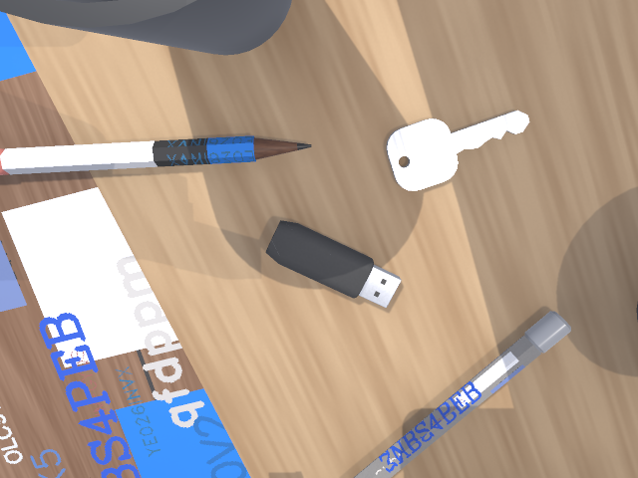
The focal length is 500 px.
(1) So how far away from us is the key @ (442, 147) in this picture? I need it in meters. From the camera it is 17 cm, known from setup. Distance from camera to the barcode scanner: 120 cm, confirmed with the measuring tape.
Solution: 0.17
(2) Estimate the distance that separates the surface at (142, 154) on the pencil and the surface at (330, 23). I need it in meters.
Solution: 0.075
